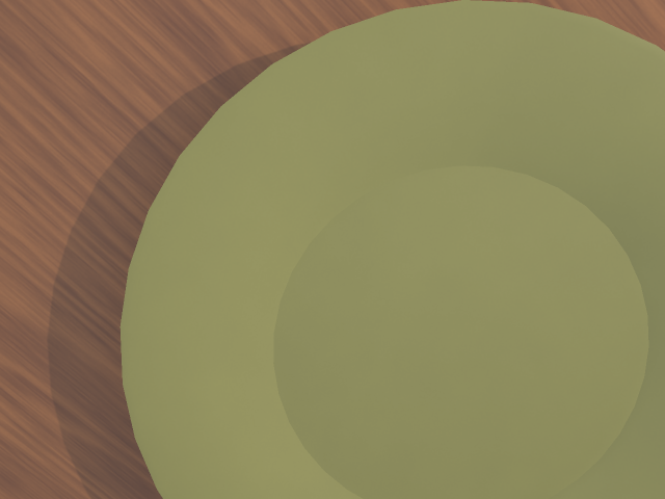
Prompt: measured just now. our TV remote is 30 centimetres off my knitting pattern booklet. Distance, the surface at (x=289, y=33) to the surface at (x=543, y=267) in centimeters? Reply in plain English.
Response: Between the surface at (x=289, y=33) and the surface at (x=543, y=267), the distance is 12.2 cm.

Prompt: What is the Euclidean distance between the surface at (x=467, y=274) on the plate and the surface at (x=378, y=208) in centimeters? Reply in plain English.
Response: The surface at (x=467, y=274) on the plate and the surface at (x=378, y=208) are 4 cm apart.

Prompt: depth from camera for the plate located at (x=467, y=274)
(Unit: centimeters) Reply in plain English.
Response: The camera sees the plate located at (x=467, y=274) at a depth of 20.6 cm.

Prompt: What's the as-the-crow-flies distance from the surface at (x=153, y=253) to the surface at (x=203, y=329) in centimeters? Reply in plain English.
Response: In the real scene, the surface at (x=153, y=253) and the surface at (x=203, y=329) are separated by 3.2 cm, point to point.

